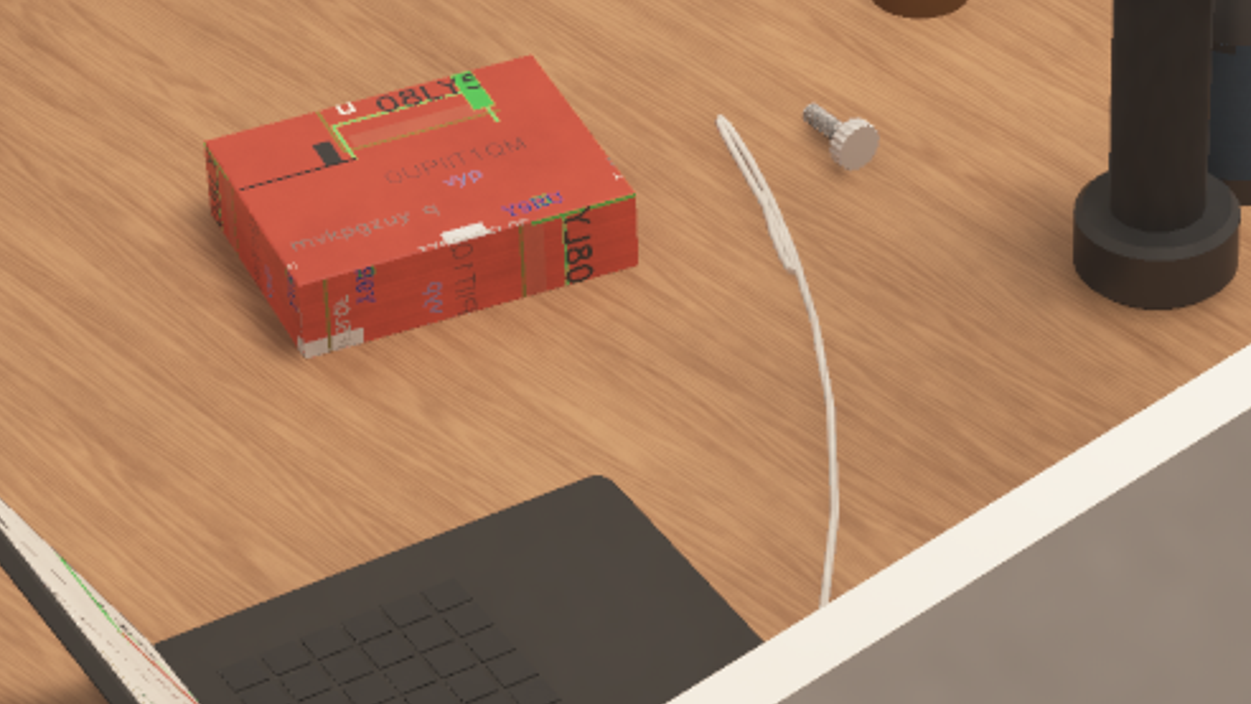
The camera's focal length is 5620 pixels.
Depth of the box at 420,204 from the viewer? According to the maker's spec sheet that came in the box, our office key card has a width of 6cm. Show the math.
True span ≈ 17.1 cm
Edges: (239, 254), (604, 152)
Apparent span = √((604 − 239)² + (254 − 152)²) = 379 px
Depth = focal length × true span ÷ apparent span = 5620 × 17.1 ÷ 379 = 253.6 cm
